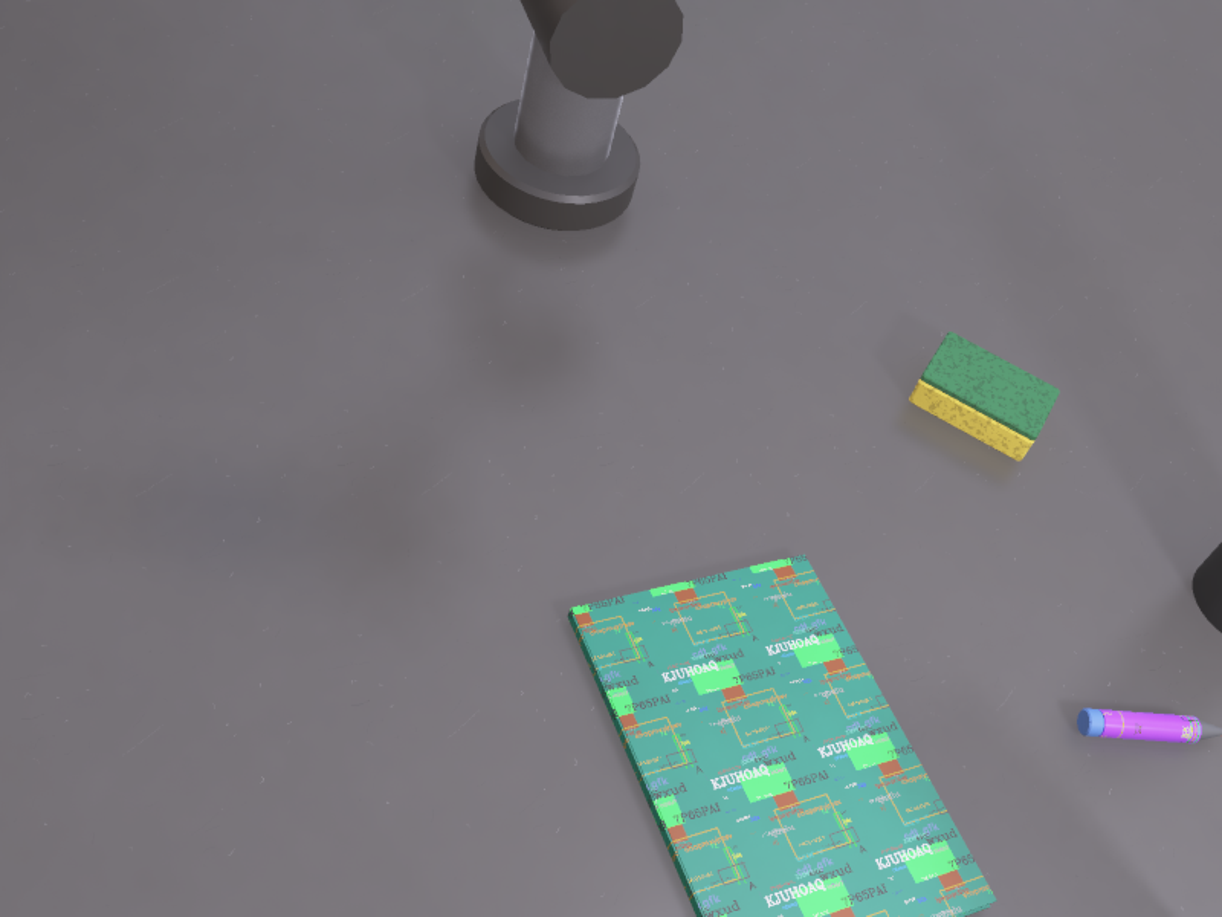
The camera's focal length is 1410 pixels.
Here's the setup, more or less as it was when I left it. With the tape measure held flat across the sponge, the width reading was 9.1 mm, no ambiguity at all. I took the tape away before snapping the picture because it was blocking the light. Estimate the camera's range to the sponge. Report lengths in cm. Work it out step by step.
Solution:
9.1 mm can't be right, so I'll go by the picture.
True size ≈ 9.1 cm
Edge pixels: (928, 365), (1041, 426)
Apparent size = √((1041 - 928)² + (426 - 365)²) = 128 px
Depth = focal length · true size / apparent size = 1410 · 9.1 / 128 = 100.2 cm
